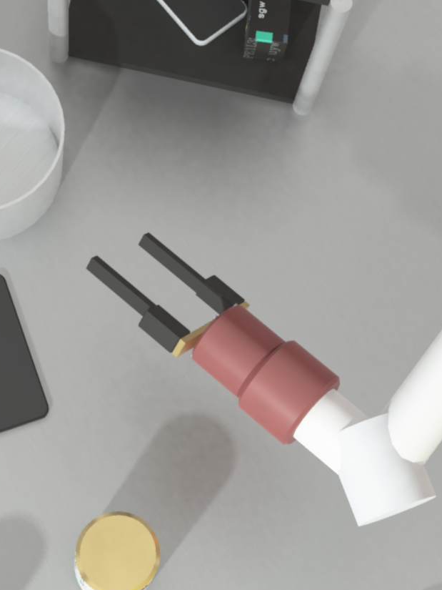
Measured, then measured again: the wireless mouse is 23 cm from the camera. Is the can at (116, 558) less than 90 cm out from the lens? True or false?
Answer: false
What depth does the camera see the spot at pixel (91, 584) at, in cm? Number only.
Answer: 126
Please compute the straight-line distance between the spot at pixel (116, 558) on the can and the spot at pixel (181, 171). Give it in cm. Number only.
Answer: 42
